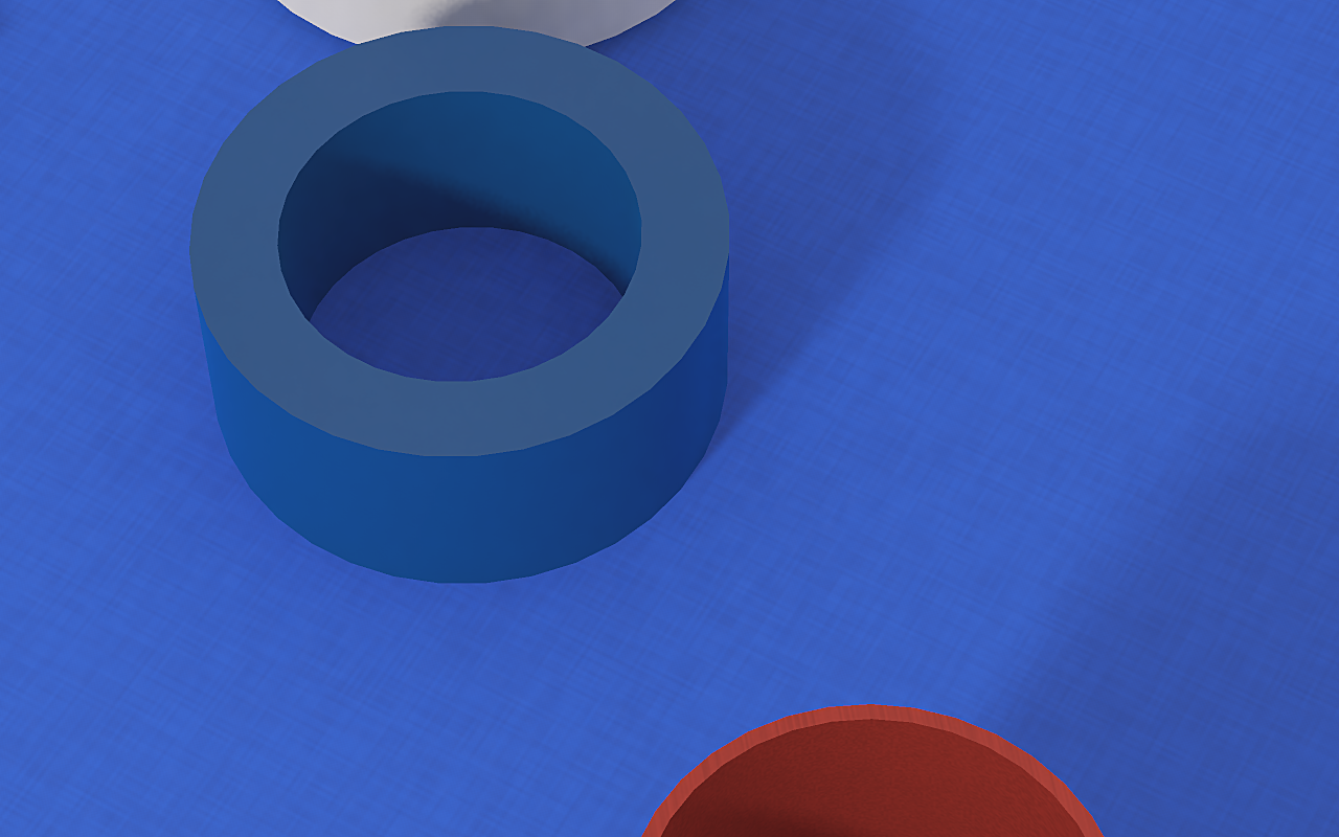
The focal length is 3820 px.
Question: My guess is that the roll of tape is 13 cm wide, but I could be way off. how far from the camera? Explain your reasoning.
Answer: Real size ≈ 10.9 cm
Edge pixels: (197, 304), (727, 304)
Apparent size = 727 - 197 = 530 px
Depth = focal length × real size / apparent size = 3820 × 10.9 / 530 = 78.6 cm
